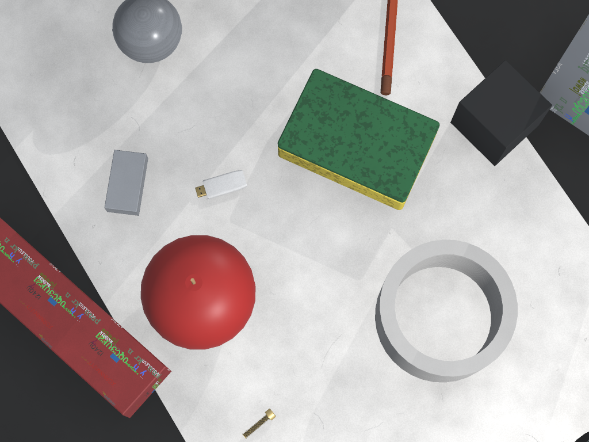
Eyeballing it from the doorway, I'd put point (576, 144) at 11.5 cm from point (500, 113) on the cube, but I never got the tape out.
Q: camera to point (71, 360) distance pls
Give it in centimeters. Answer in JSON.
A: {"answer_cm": 78.3}
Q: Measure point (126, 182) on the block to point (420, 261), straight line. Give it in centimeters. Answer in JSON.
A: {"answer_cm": 22.9}
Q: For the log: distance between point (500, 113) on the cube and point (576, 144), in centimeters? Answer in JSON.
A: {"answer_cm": 8.5}
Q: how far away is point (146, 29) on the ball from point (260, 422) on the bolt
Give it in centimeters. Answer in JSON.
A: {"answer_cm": 30.2}
